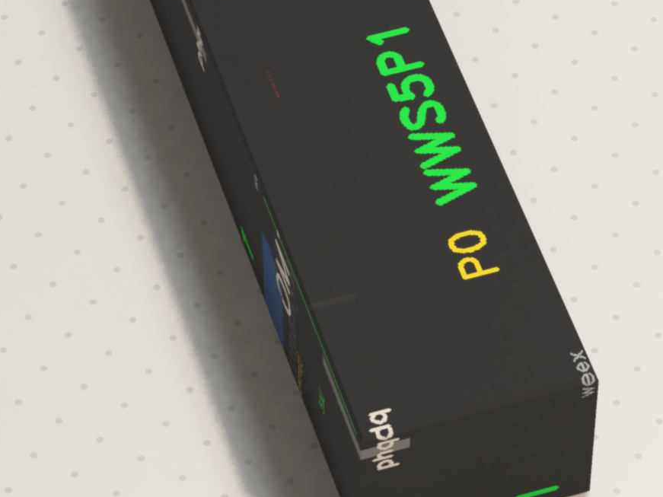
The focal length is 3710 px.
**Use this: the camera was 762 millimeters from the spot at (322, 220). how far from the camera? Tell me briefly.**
Using the given value, 762 millimeters.

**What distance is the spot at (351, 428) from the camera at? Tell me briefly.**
The camera is 734 millimeters from the spot at (351, 428).

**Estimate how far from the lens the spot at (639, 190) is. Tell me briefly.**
That's 818 millimeters.

